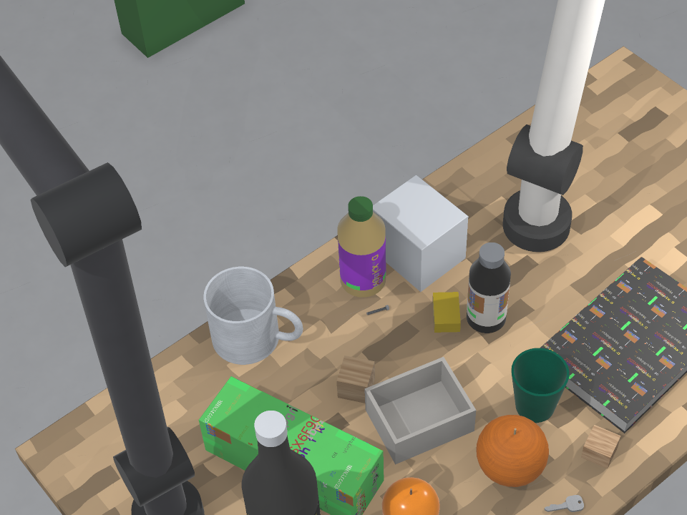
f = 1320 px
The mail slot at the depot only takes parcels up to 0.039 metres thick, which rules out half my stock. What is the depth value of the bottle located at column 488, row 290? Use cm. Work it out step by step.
Real span ≈ 5.0 cm
Endpoints: (468, 285), (509, 289)
Apparent span = √((509 - 468)² + (289 - 285)²) = 41 px
Depth = focal length · real span / apparent span = 1320 · 5.0 / 41 = 161.0 cm
